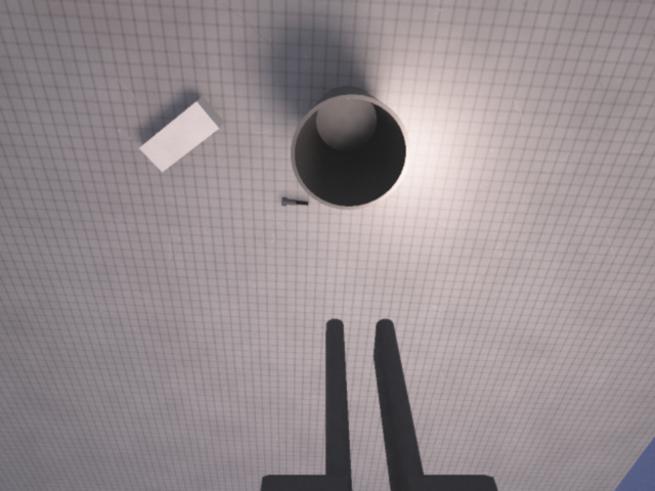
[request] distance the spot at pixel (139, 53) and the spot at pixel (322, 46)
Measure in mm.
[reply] 162 millimeters.
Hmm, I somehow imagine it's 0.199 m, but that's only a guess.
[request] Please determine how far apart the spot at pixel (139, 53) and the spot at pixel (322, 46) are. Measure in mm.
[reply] 162 millimeters.
